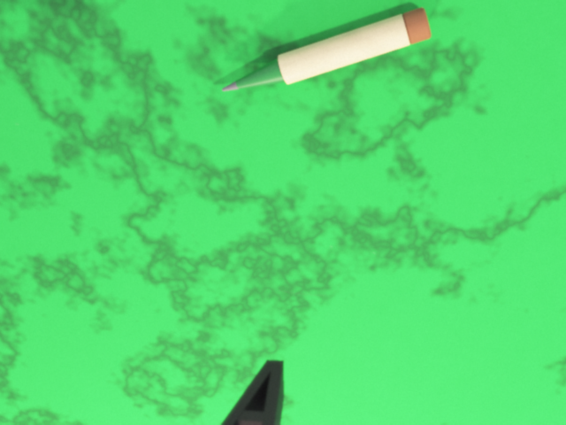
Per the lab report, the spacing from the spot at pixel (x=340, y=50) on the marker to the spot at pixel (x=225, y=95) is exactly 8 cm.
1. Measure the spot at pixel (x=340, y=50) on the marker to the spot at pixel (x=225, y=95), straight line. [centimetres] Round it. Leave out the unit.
8
